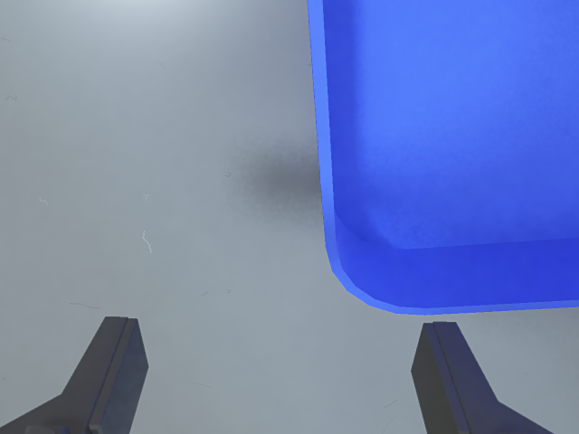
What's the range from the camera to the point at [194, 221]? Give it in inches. 7.8
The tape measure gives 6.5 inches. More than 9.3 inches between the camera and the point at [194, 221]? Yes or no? No
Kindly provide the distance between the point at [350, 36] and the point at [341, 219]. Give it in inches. 2.4
